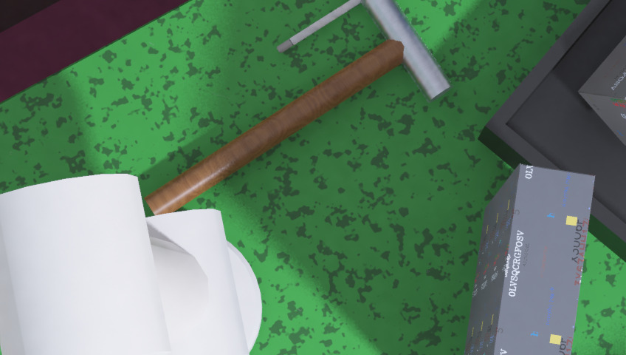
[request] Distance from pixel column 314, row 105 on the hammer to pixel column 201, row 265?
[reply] About 0.26 m, straight-line.
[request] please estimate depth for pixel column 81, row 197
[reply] The depth is 1.21 m.
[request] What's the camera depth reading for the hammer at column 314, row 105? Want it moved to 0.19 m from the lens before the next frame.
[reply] 1.68 m, roughly.
